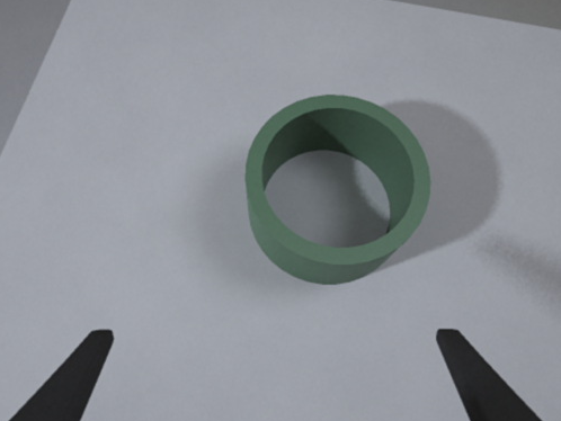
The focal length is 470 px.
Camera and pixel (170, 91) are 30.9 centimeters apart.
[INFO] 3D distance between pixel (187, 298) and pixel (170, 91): 13.9 centimeters.
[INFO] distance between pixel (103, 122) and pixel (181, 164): 6.1 centimeters.
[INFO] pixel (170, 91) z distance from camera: 30.9 centimeters.
